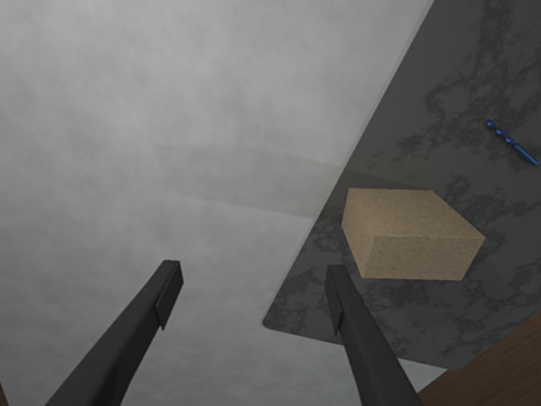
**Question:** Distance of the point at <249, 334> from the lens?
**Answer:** The camera is separated from the point at <249, 334> by 45.7 cm.

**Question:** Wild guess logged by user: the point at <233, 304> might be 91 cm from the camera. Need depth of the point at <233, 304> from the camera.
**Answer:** The distance from the camera to the point at <233, 304> is 41.7 cm.

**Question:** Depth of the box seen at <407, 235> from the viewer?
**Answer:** Seen from the camera, the box seen at <407, 235> lies at a depth of 22.8 cm.

